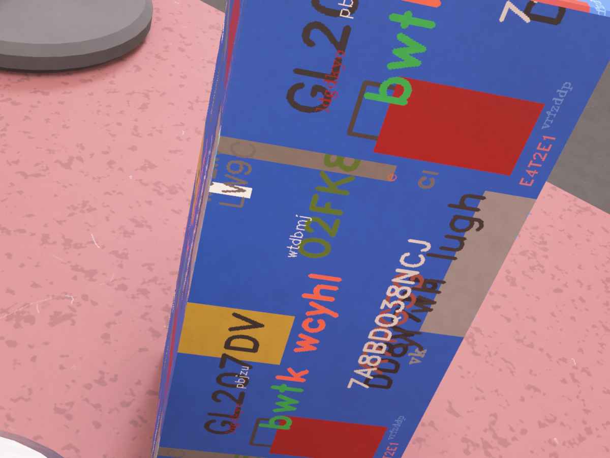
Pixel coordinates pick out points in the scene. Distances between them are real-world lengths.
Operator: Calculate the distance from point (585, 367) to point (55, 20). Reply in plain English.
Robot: Just about 33.3 centimetres.
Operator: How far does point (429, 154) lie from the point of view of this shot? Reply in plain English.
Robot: Estimated at 17 centimetres.
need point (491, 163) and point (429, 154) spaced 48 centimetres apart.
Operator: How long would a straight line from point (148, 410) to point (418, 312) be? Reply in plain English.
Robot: Looks like 14 centimetres.
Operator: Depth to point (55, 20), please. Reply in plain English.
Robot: Maybe 46 centimetres.
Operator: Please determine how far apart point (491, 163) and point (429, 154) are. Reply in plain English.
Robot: They're about 1.3 centimetres apart.
